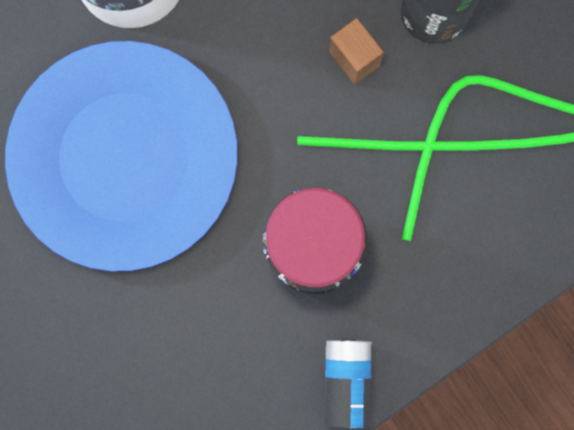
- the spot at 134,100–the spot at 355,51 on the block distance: 176 mm.
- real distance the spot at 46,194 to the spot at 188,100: 131 mm.
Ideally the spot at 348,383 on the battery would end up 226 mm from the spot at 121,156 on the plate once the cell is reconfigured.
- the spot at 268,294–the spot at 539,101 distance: 255 mm.
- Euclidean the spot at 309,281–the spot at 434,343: 146 mm.
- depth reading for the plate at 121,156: 691 mm.
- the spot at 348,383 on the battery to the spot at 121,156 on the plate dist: 245 mm.
